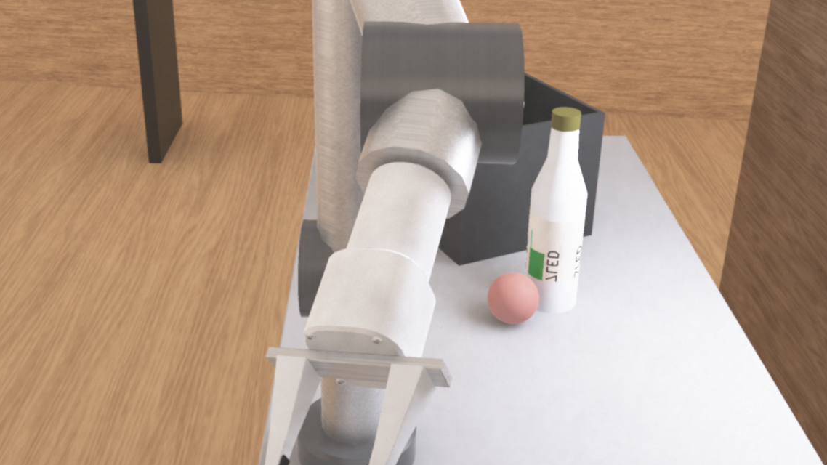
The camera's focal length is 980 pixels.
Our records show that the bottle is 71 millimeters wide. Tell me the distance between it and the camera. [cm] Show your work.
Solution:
Physical size = 7.1 cm (your figure)
Endpoints: (530, 207), (584, 212)
Apparent size = √((584 − 530)² + (212 − 207)²) = 54 px
Depth = focal length × physical size ÷ apparent size = 980 × 7.1 ÷ 54 = 128.9 cm
